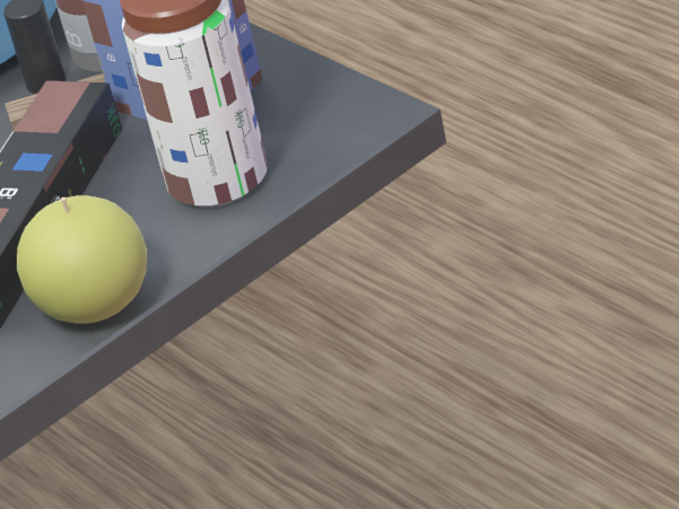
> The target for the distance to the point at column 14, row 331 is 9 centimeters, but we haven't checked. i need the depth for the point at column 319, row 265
about 249 centimeters
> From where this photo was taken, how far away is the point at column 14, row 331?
about 142 centimeters
